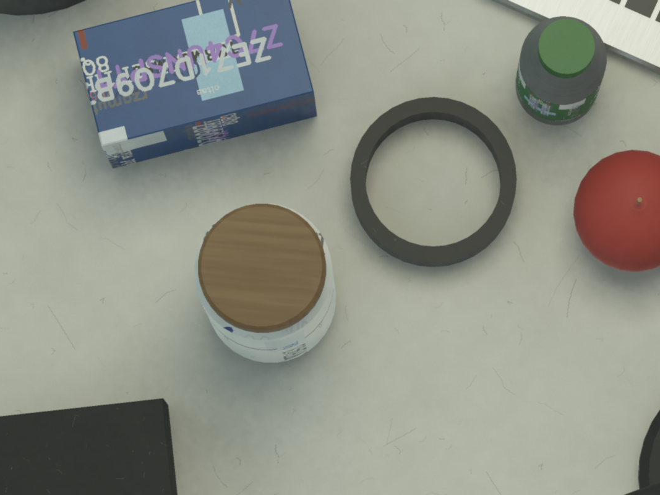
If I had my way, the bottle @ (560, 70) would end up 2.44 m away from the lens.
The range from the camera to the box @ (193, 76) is 1.85 m.
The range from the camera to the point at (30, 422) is 1.86 m.
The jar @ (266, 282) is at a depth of 1.77 m.
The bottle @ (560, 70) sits 1.81 m from the camera.
